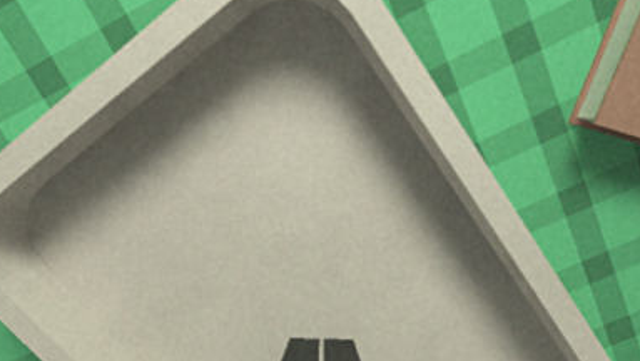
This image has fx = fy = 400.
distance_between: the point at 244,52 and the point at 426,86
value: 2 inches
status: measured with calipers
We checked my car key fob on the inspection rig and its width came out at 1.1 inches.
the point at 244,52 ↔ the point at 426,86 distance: 2 inches
